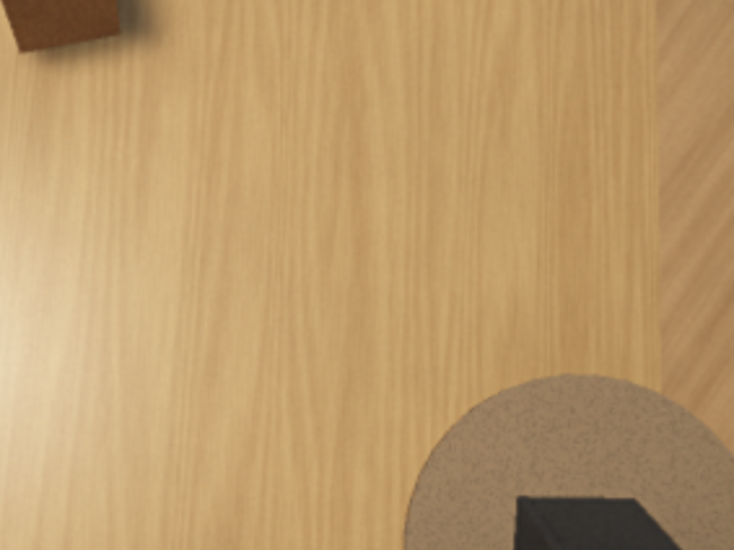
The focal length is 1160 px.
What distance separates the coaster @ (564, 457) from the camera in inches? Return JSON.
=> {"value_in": 12}
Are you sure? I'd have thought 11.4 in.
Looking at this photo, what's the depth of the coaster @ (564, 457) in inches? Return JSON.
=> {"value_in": 12}
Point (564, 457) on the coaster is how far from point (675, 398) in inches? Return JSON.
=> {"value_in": 1.4}
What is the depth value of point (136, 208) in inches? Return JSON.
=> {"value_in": 11.9}
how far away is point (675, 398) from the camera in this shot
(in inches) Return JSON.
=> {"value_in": 12.5}
